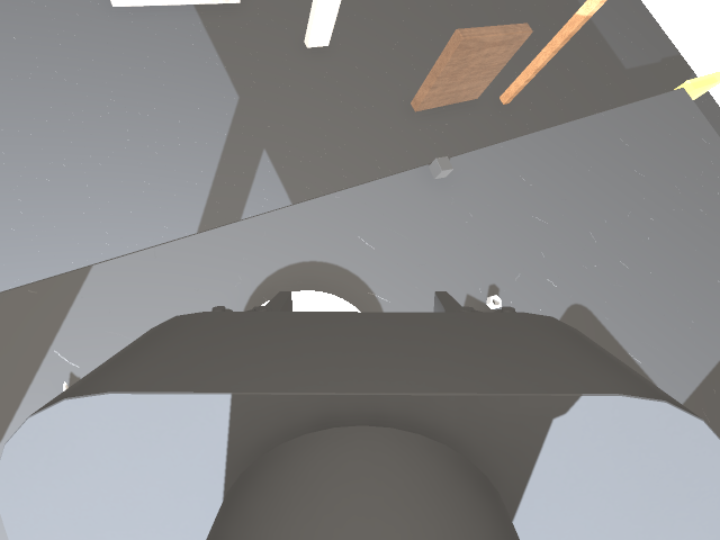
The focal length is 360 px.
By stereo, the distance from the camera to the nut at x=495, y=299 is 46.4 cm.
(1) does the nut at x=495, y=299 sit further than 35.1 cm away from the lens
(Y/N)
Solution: Y.
